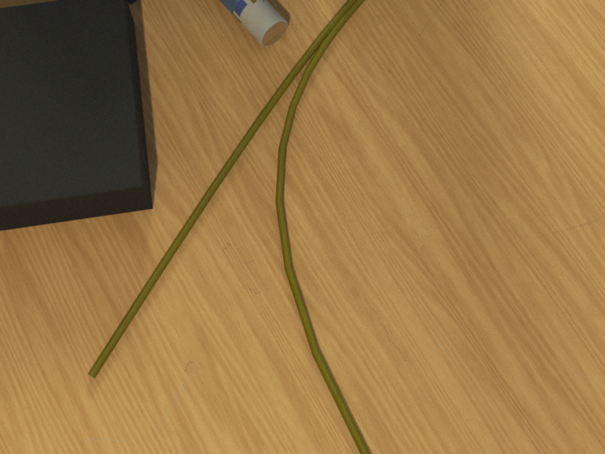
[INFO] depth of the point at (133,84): 19.6 in
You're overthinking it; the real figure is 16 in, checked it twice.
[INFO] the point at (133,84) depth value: 16 in
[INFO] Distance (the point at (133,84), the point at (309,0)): 4.2 in
